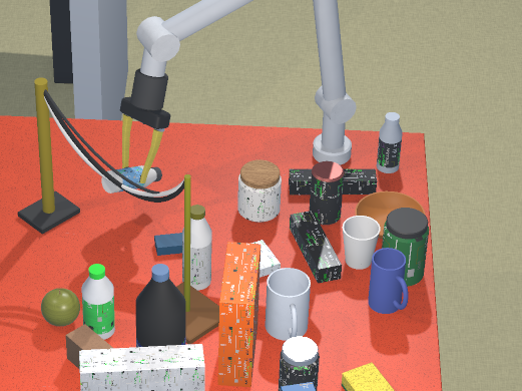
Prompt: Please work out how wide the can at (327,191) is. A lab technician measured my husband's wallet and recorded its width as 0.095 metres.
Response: Around 0.06 metres, I'd say.

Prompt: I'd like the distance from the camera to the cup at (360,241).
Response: Around 3.51 metres.

